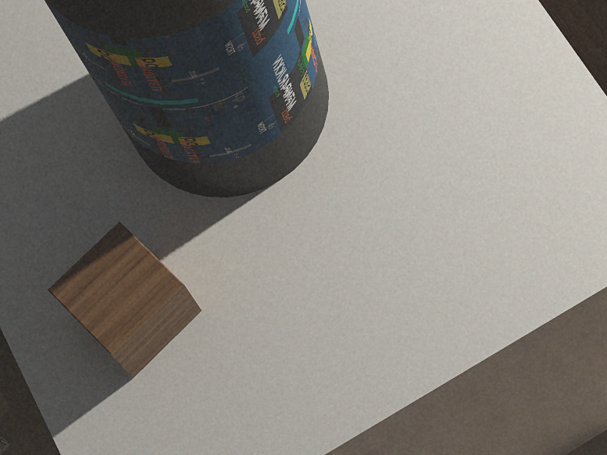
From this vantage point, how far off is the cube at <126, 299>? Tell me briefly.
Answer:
The camera is separated from the cube at <126, 299> by 59.8 cm.
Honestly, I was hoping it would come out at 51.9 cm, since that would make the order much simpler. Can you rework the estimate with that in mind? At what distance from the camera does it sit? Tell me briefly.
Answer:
The z-distance from the camera to the cube at <126, 299> is 59.8 cm.
